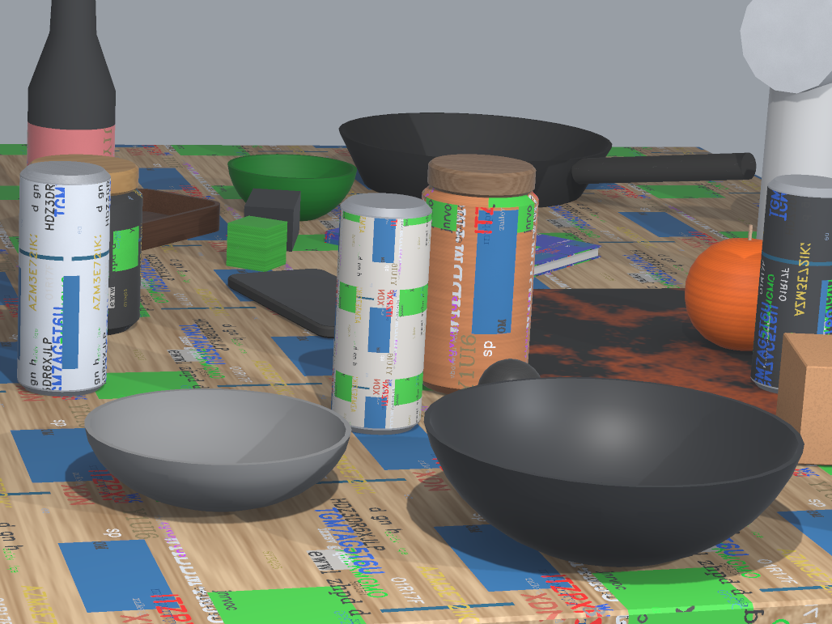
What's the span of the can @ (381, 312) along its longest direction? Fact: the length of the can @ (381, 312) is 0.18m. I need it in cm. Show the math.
Real size ≈ 18.0 cm (as stated)
No estimate is needed, so the answer is 18.0 cm.
